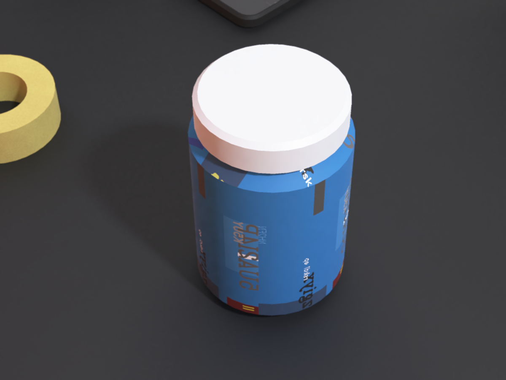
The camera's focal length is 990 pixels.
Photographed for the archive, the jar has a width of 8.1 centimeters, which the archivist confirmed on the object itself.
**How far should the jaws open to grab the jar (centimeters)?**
8.1 centimeters

